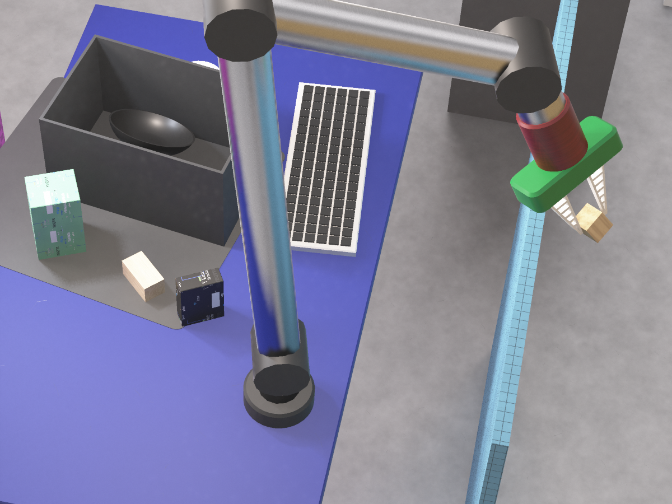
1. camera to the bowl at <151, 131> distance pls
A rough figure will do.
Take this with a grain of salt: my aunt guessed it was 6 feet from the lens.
9 feet
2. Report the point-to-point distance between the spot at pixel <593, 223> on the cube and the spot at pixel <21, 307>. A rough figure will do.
3 feet
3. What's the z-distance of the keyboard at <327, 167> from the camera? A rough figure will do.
9 feet
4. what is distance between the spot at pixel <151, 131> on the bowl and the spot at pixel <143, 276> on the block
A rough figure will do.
1 foot
